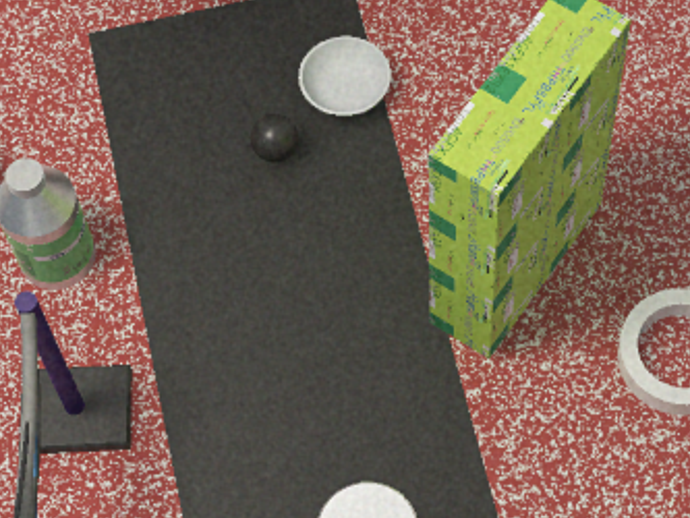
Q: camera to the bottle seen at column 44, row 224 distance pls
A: 5 ft.
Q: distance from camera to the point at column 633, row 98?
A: 5.5 ft.
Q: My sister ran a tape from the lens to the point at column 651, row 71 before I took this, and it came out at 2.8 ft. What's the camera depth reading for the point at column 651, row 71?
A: 2.8 ft.
